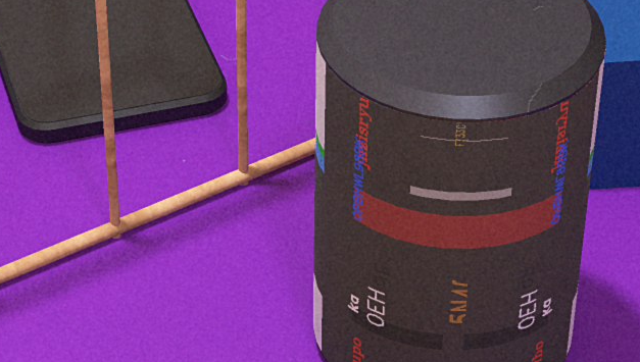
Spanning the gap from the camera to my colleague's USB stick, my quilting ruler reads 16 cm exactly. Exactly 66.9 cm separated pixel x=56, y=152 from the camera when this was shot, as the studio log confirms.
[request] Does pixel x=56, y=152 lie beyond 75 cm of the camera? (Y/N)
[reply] N.
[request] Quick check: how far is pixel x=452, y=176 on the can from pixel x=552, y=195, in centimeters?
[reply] I get 3 cm.
